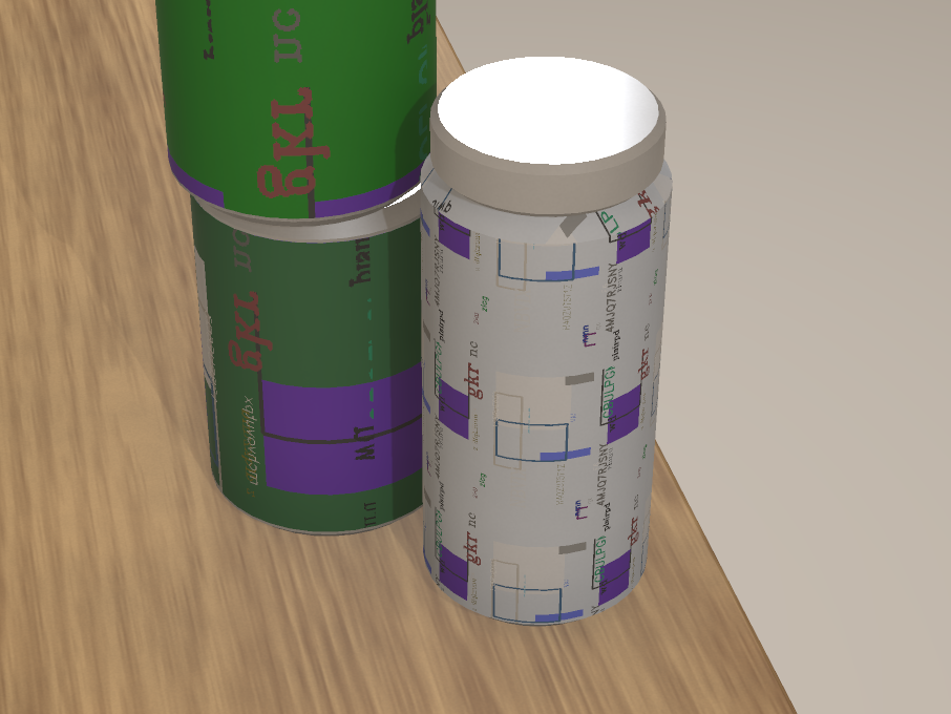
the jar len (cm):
15.7
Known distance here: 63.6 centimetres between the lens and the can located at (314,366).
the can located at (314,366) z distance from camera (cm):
63.6
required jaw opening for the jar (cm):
6.3
